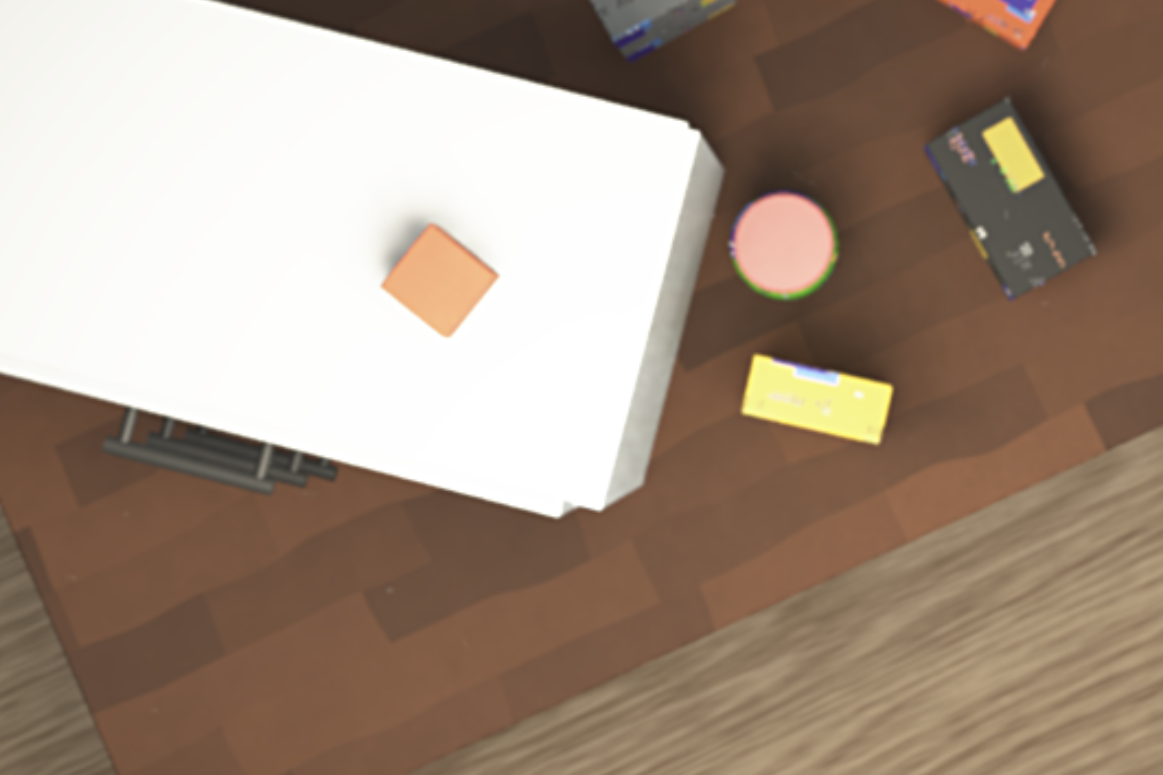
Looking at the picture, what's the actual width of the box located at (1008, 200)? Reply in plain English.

Something like 0.2 ft.

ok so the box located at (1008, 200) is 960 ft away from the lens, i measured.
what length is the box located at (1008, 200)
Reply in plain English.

It measures roughly 0.4 ft.

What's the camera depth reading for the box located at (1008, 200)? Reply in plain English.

That 960 ft doesn't fit this picture. I'd estimate 7.7 ft.

